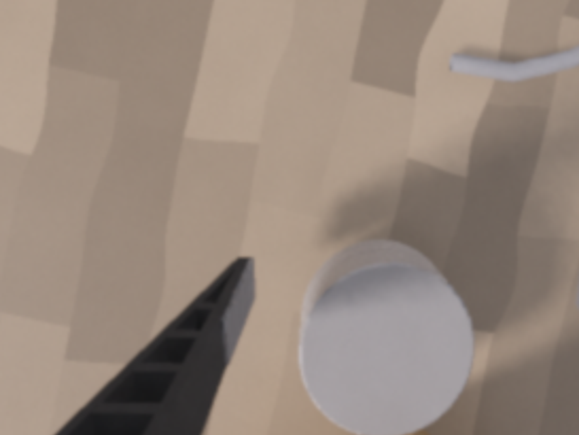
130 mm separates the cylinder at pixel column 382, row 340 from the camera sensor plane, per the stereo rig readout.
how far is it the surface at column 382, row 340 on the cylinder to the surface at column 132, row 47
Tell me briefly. Straight line: 91 mm.
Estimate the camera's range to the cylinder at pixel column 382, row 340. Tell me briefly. You said it's 130 mm.
